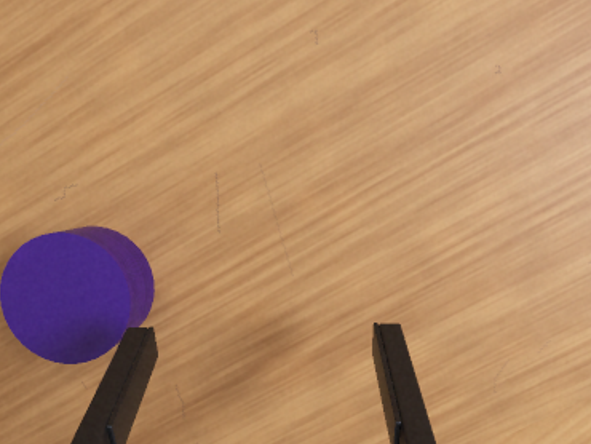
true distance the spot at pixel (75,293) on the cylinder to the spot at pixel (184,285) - 3.4 cm
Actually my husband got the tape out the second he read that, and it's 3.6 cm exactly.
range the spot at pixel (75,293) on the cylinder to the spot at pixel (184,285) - 3.6 cm
